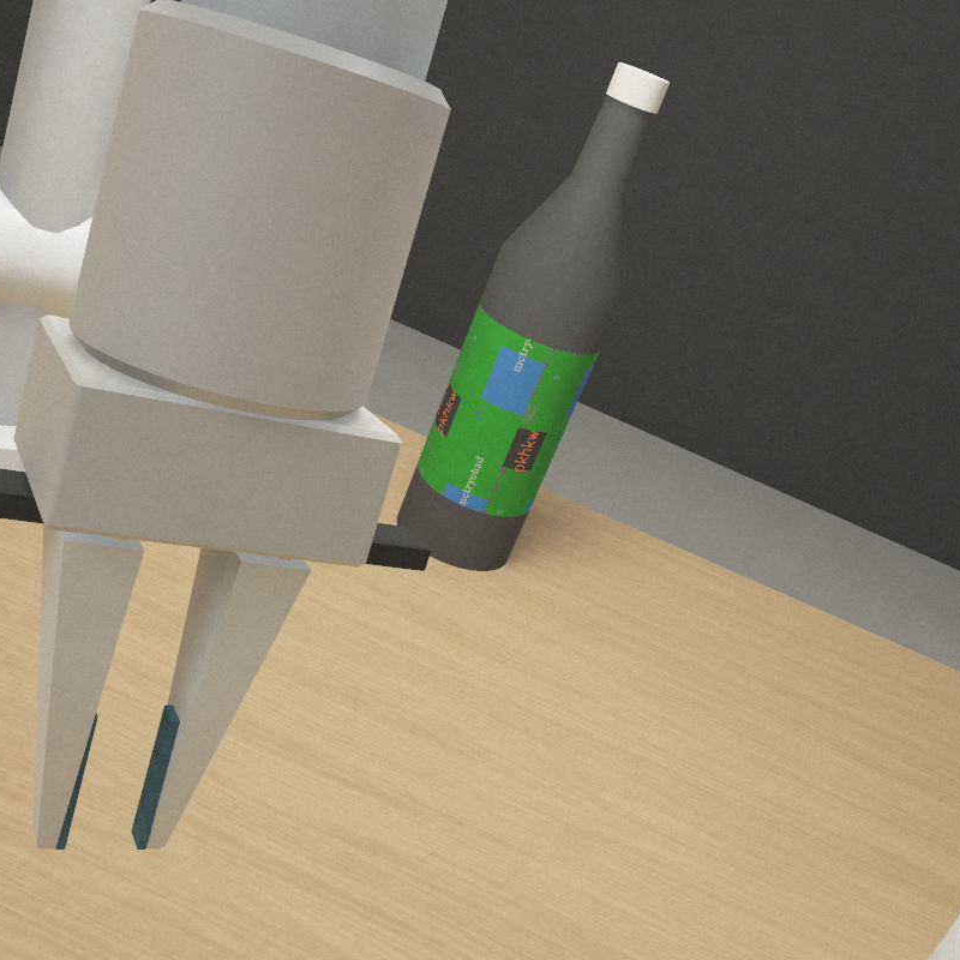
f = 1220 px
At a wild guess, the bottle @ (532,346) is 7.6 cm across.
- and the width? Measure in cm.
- About 7.3 cm across.
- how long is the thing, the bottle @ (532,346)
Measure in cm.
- Roughly 30.1 cm at its longest.
